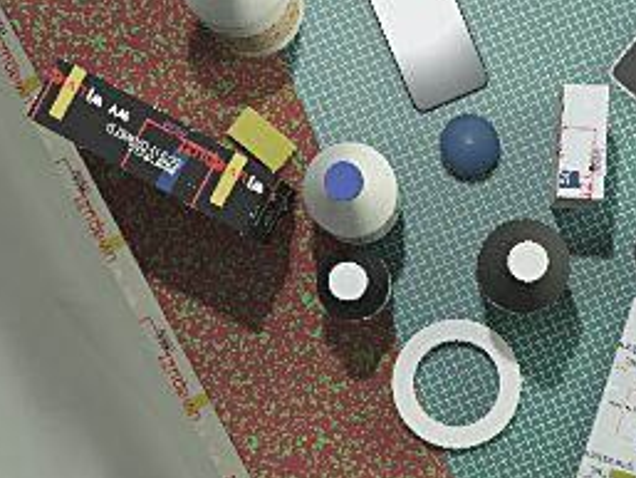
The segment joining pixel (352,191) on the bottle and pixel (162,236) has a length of 0.4 m.
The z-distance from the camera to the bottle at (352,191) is 2 m.
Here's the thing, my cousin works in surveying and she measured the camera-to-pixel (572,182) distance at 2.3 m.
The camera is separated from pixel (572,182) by 2.3 m.
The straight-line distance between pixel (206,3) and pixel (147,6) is 0.3 m.
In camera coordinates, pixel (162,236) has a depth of 2.5 m.
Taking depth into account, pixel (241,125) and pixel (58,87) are 0.3 m apart.
